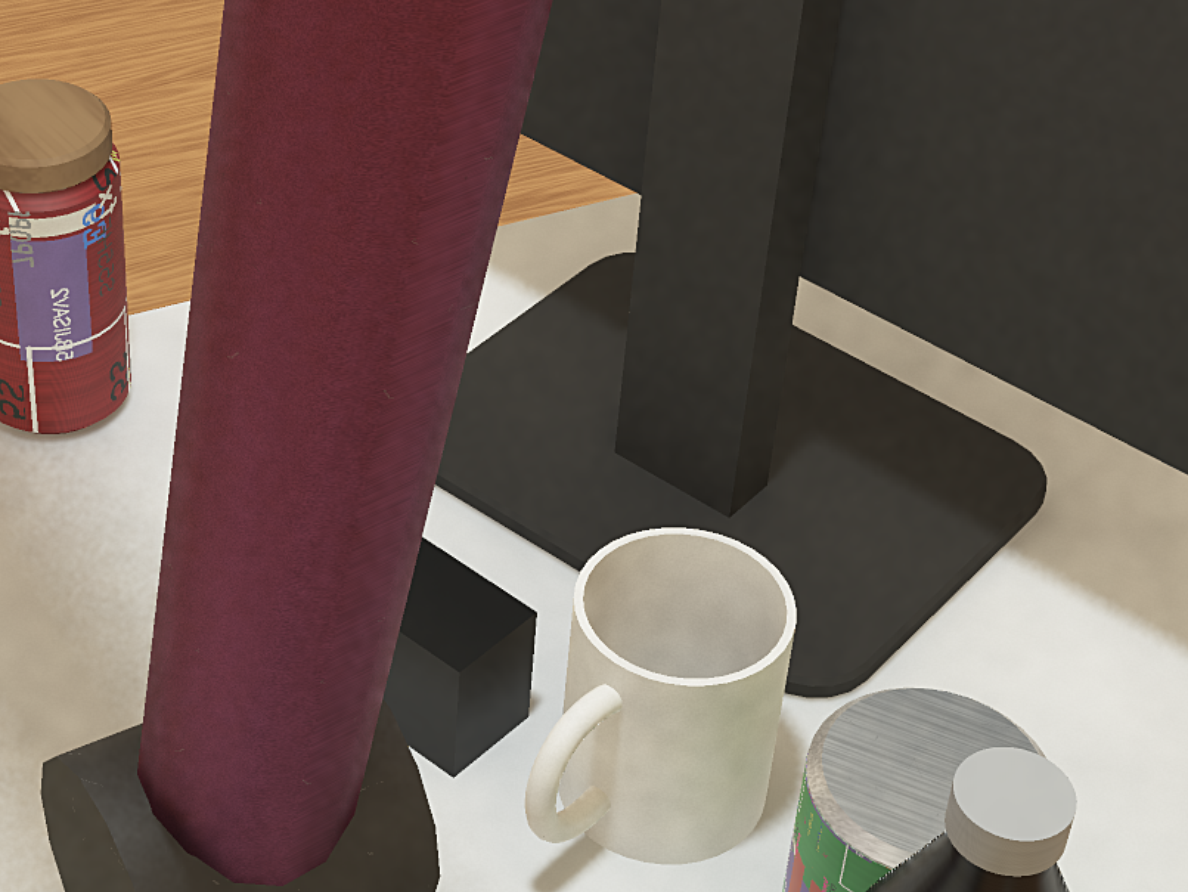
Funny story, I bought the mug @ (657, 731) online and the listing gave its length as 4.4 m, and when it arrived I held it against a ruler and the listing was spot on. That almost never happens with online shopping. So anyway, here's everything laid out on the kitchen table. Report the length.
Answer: I think there's been a mix-up: it looks like 4.4 in, not 4.4 m.
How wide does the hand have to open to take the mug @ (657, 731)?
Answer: 2.8 in
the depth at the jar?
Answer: 38.3 in
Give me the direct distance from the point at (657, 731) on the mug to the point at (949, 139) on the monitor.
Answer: 8.6 in
